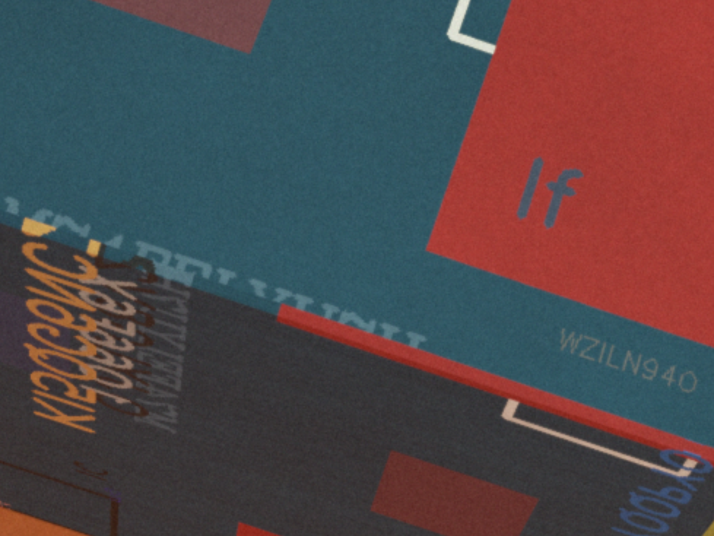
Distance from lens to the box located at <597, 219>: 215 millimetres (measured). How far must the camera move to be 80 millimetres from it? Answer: That comes to 135 millimetres.
